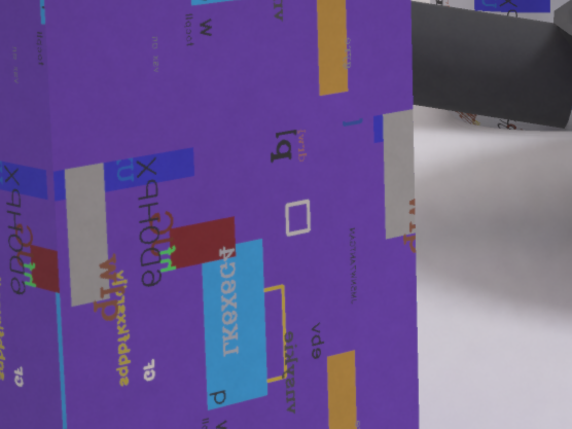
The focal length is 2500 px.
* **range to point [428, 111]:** 27.9 inches.
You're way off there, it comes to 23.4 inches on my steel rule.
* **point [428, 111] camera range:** 23.4 inches.
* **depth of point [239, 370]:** 10.4 inches.
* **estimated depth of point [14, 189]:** 9.9 inches.
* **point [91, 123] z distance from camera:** 9.8 inches.
